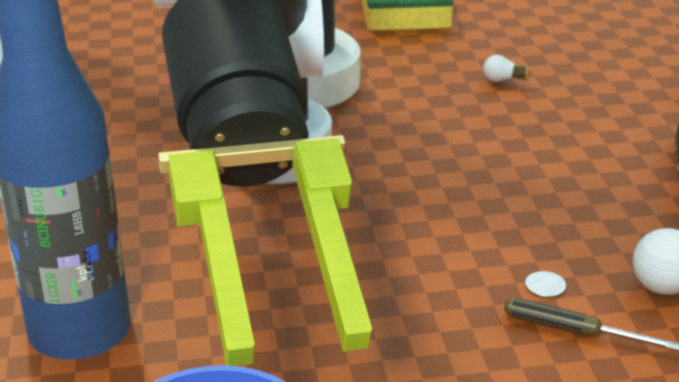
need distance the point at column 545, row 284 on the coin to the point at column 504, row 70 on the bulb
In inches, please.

10.4 inches

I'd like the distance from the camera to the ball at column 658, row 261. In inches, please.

26.9 inches

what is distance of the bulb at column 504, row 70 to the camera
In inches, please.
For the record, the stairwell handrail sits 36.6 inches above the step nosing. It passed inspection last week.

36.5 inches

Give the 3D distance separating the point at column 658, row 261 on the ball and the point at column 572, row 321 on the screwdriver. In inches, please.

2.5 inches

